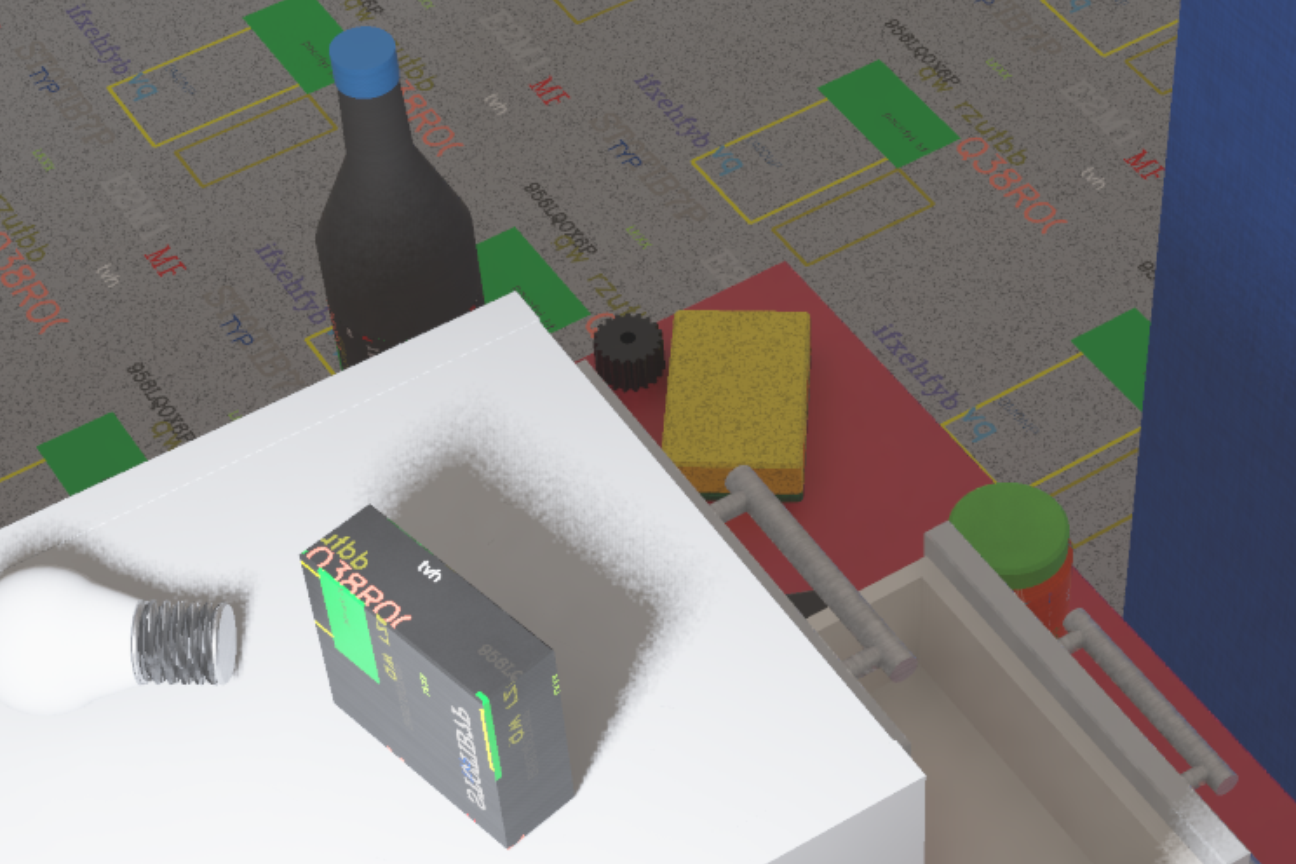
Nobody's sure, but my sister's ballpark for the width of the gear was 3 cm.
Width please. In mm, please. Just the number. 37
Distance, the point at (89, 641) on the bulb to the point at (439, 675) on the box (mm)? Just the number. 121
